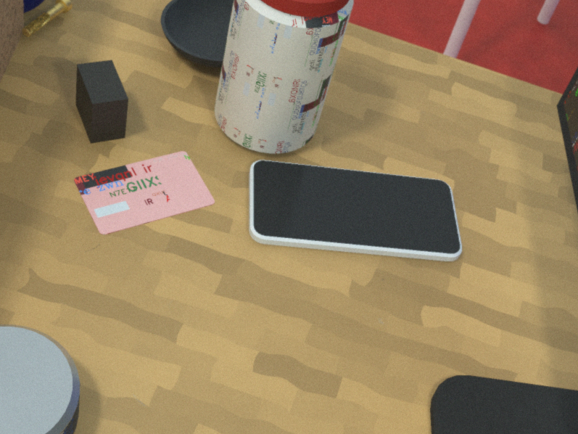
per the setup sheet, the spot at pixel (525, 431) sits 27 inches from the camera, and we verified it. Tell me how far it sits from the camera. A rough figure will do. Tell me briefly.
I'll go with the given 27 inches.
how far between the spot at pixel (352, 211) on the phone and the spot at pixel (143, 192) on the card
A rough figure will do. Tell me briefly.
It comes to 7 inches.
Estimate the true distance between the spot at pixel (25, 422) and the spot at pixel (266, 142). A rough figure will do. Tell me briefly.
I get 13 inches.
